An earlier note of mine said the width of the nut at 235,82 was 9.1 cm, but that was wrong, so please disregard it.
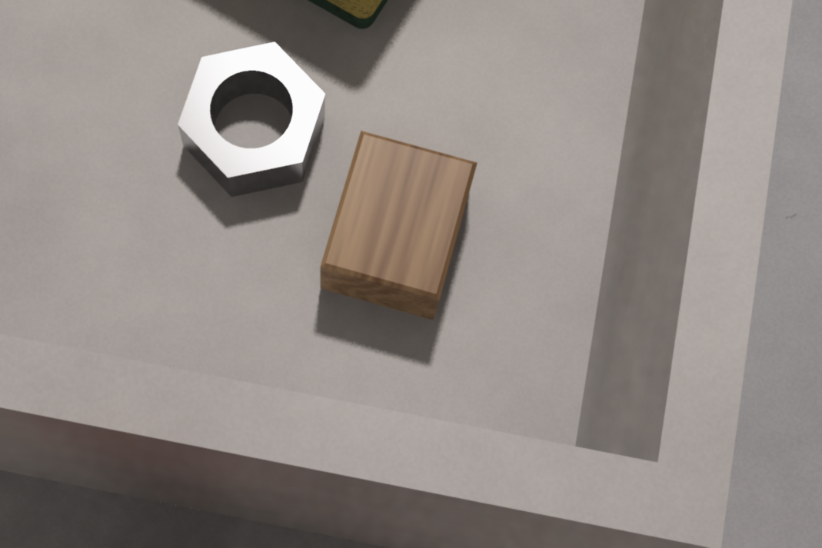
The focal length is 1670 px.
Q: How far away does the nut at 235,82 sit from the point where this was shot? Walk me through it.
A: True size ~ 3.6 cm
Edge pixels: (180, 134), (323, 104)
Size in the image = sqrt((323 - 180)**2 + (134 - 104)**2) = 146 px
Distance from the camera = focal length * true size / size in the image = 1670 * 3.6 / 146 = 41.2 cm
